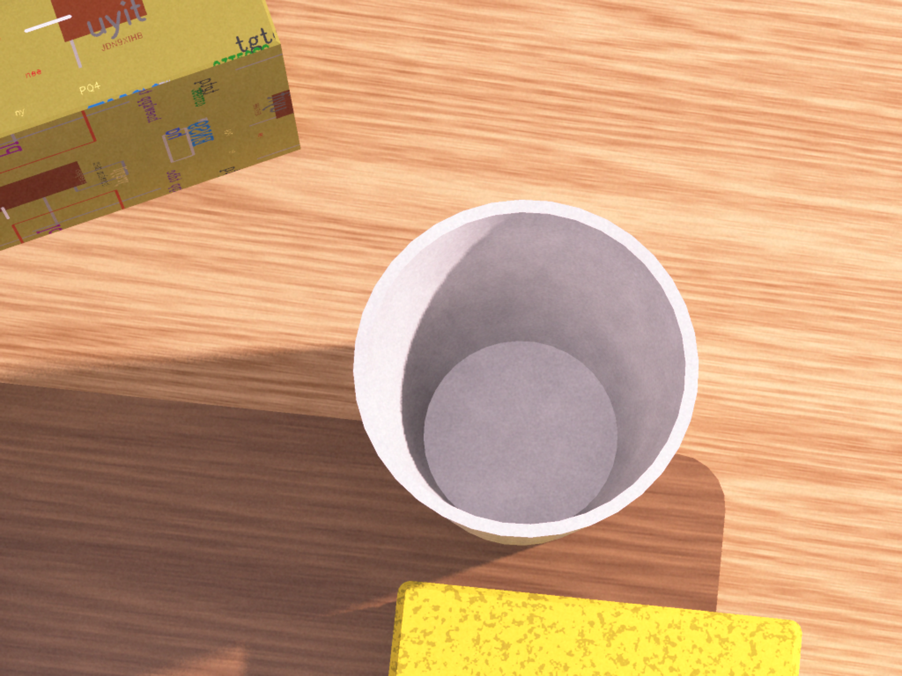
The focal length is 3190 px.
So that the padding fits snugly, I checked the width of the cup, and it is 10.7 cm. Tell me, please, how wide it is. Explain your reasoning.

Real size ≈ 10.7 cm (as stated)
Answer: 10.7 cm
